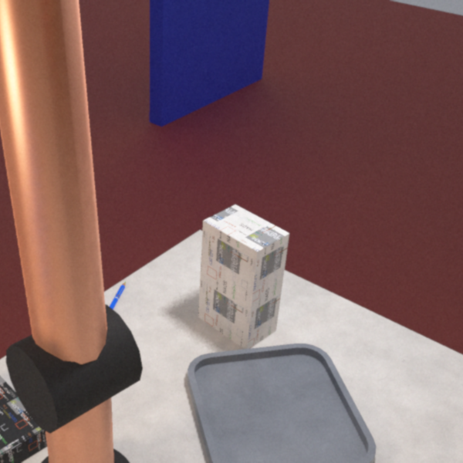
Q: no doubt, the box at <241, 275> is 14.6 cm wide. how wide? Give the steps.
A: True size ≈ 14.6 cm (as stated)
So the width is 14.6 cm.
